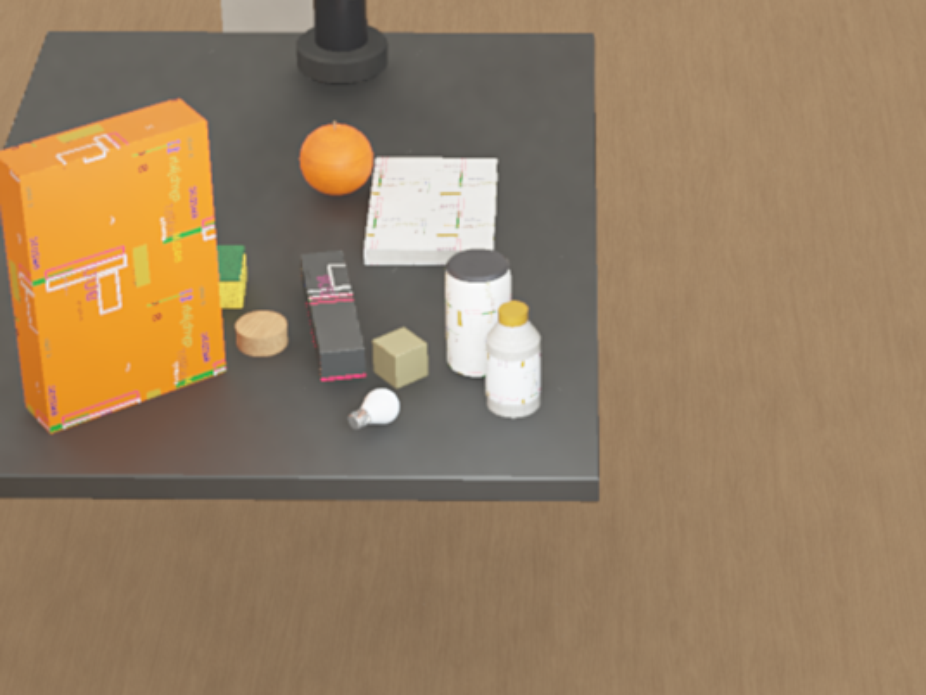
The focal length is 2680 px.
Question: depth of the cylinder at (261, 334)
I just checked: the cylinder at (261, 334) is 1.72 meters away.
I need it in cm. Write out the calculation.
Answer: Distance = 172.0 cm, as given
So the depth is 172.0 cm.
